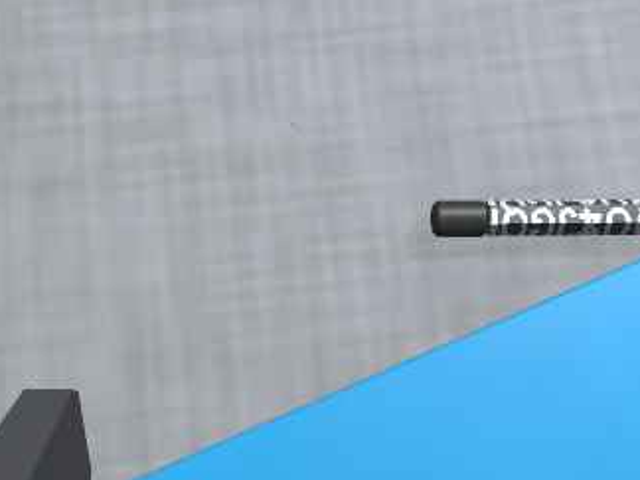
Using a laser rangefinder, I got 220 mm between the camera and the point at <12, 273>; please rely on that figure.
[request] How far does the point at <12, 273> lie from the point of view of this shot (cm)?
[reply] 22 cm
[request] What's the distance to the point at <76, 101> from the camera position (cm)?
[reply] 23 cm
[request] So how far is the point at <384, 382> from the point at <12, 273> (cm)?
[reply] 10 cm
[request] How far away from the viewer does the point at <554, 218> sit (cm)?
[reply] 21.5 cm
